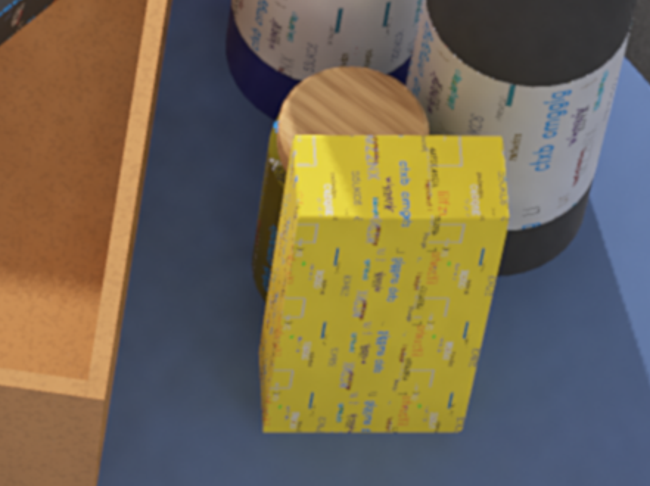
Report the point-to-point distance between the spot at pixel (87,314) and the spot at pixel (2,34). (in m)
About 0.13 m.
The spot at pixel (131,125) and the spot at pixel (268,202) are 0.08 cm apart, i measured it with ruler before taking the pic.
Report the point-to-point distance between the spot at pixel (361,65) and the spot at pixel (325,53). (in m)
About 0.02 m.
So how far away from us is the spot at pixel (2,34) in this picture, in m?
About 2.45 m.
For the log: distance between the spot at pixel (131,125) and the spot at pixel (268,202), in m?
About 0.08 m, going by the photo. Is 0.08 cm a typo?
